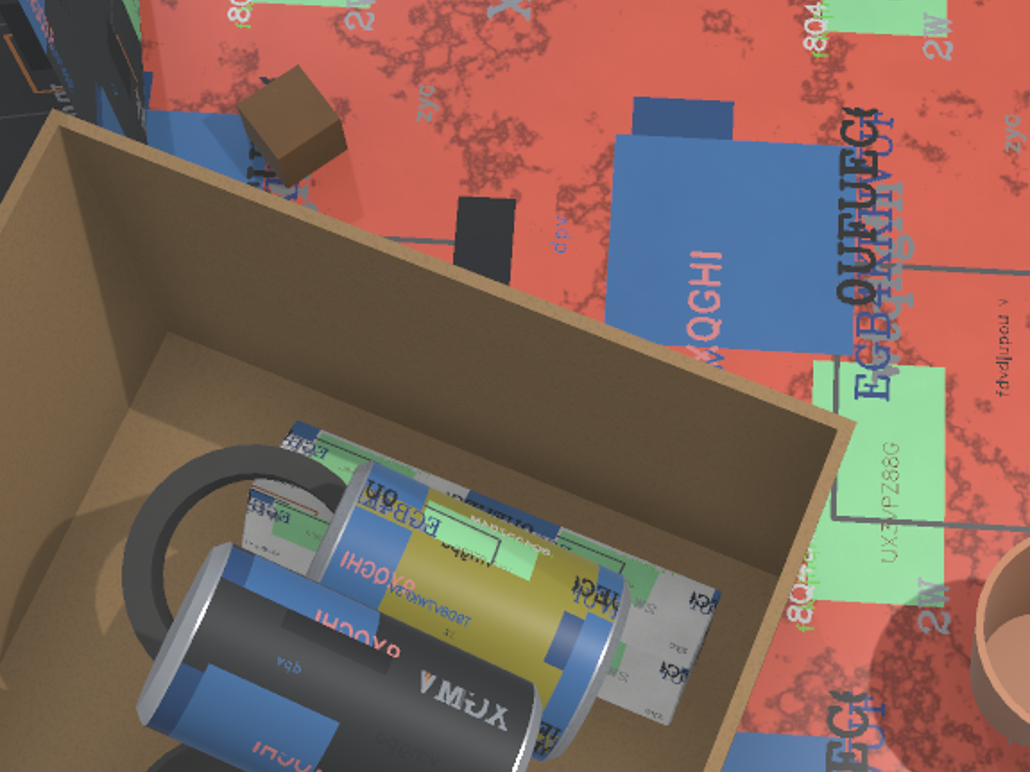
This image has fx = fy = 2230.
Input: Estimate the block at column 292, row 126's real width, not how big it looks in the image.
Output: ~36 millimeters
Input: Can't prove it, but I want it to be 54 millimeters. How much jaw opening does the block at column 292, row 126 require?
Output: ~36 millimeters
